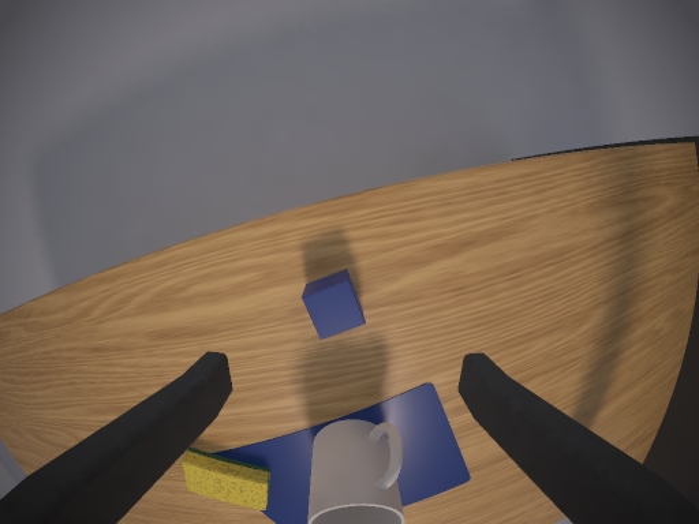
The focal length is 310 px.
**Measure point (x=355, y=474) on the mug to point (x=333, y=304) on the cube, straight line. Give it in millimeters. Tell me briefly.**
My estimate is 147 millimeters.

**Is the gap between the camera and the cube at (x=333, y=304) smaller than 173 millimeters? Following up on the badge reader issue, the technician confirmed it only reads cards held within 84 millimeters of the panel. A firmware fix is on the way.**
No

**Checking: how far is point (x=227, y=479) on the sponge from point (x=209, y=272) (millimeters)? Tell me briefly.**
The distance is about 244 millimeters.

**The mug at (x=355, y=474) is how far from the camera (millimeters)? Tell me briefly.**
213 millimeters.

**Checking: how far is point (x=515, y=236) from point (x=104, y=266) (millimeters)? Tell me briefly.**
About 1244 millimeters.

